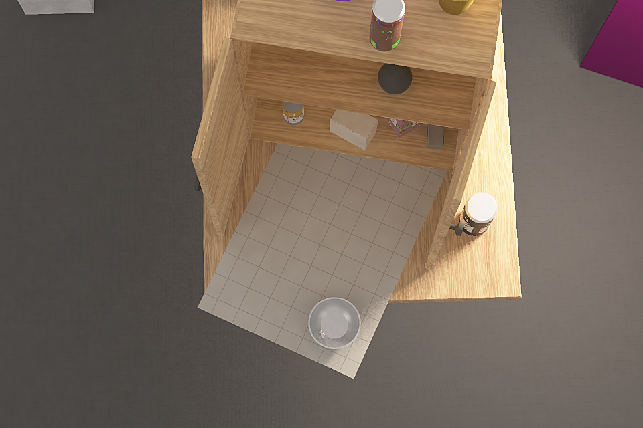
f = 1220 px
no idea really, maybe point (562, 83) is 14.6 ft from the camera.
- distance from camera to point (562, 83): 11.7 ft
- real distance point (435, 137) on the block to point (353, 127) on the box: 0.6 ft
